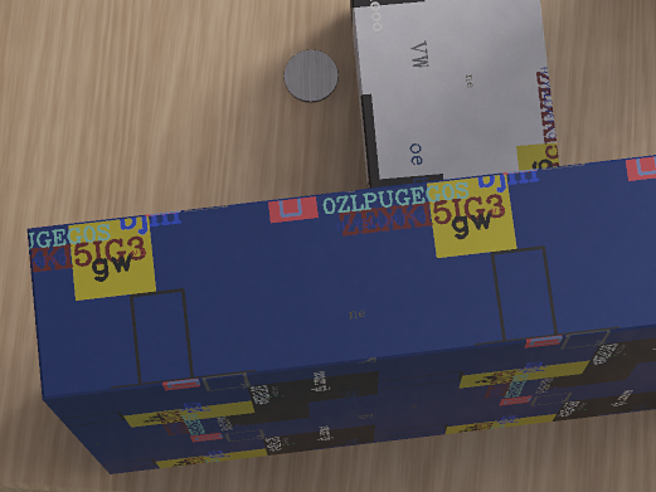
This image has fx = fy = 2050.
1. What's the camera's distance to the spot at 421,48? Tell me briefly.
0.814 m, roughly.
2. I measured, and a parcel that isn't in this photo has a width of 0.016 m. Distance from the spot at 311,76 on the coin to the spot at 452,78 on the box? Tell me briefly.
About 0.062 m, straight-line.
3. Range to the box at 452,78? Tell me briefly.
0.811 m.
